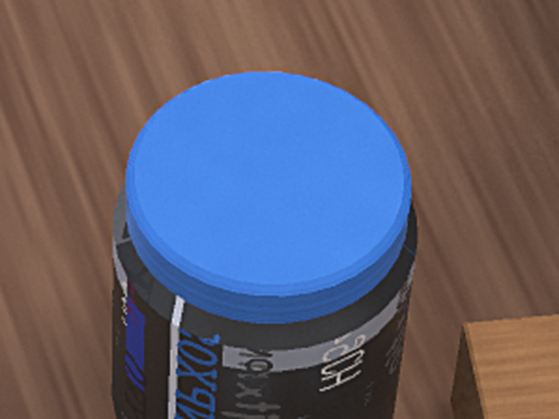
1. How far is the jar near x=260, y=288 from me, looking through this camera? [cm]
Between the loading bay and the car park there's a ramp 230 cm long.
74.9
